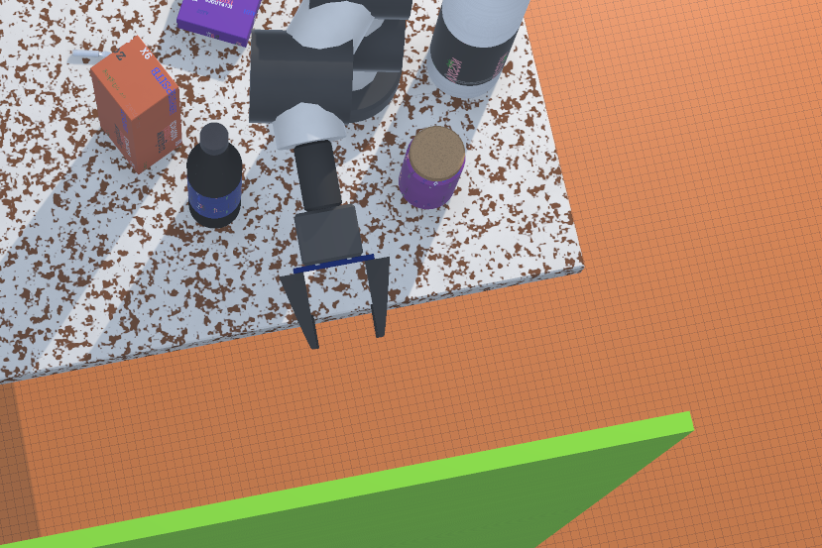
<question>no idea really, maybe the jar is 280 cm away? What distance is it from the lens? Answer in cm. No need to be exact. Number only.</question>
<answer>205</answer>
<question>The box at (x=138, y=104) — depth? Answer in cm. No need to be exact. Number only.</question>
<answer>200</answer>
